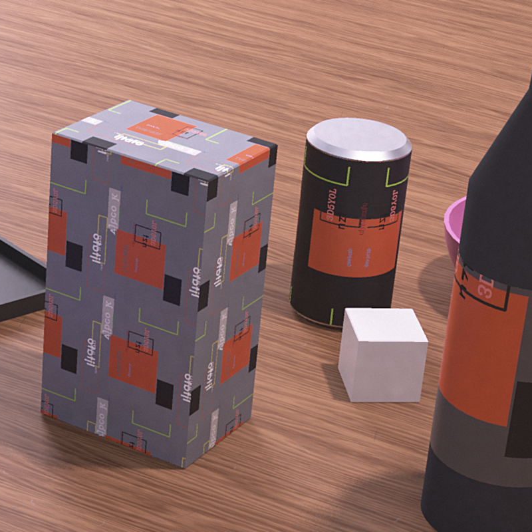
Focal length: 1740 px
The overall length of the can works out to 133 millimetres.
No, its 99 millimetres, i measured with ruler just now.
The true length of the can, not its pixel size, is 99 millimetres.
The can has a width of 48 millimetres.
